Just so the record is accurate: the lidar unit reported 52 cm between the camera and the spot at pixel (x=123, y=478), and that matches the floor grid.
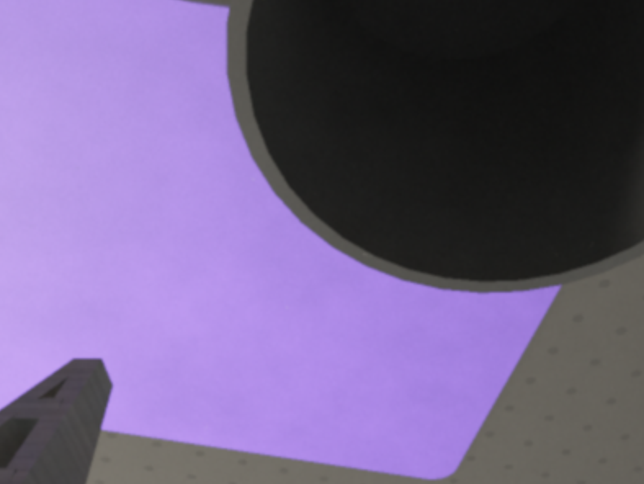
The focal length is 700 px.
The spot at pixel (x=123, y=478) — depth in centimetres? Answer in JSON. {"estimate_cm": 52}
